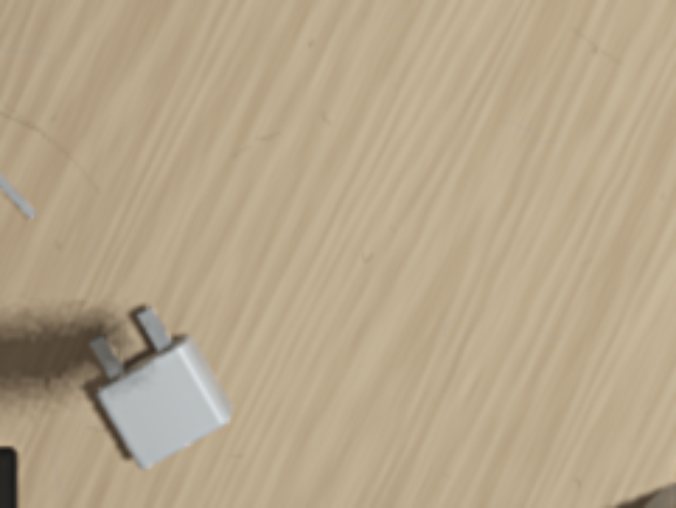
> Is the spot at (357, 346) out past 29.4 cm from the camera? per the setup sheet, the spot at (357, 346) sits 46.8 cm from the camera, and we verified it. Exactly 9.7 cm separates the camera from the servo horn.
Yep.
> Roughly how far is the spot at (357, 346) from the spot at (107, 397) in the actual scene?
11.9 cm.
